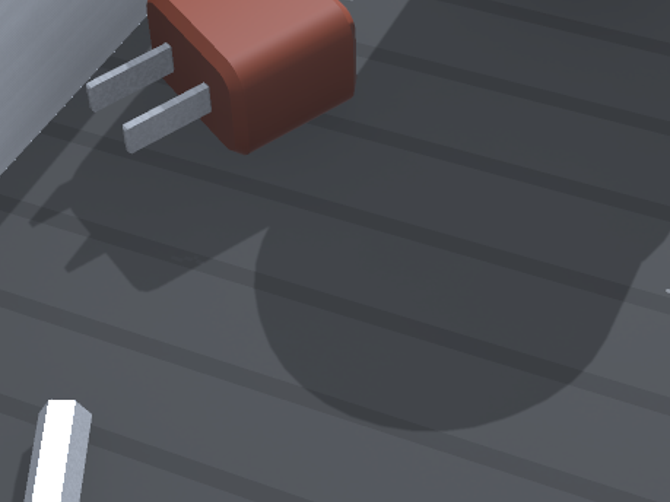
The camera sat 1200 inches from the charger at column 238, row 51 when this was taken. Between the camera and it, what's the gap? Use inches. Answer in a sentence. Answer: It looks closer to 12.1 inches, so I'd double-check that 1200 inches.
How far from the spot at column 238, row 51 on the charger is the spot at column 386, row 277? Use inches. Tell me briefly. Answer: Just about 1.8 inches.
